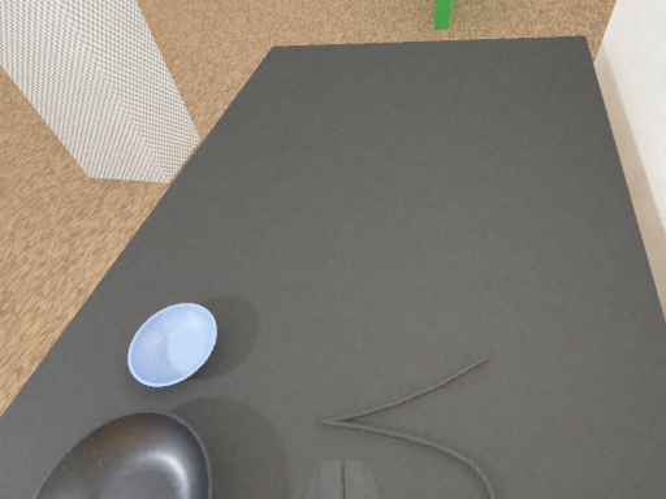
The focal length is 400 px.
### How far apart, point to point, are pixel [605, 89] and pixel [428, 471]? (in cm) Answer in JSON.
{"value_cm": 73.1}

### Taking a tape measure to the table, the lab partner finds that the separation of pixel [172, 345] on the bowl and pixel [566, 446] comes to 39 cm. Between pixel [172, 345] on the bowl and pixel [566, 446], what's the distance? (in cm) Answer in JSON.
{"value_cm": 39}

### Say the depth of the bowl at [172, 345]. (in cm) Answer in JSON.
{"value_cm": 44}

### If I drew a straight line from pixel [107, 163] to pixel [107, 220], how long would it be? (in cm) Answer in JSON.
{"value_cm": 31.9}

